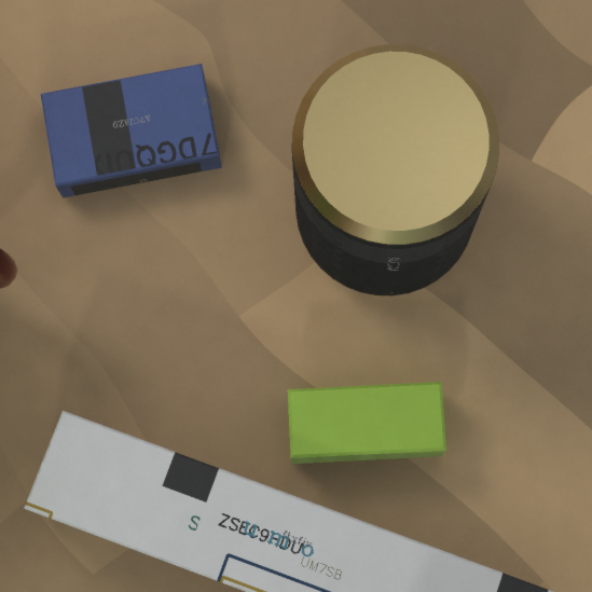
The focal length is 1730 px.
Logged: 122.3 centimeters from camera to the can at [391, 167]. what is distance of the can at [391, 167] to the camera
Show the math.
Distance from the camera = 122.3 cm (given)
There's nothing to calculate: the depth is 122.3 cm.
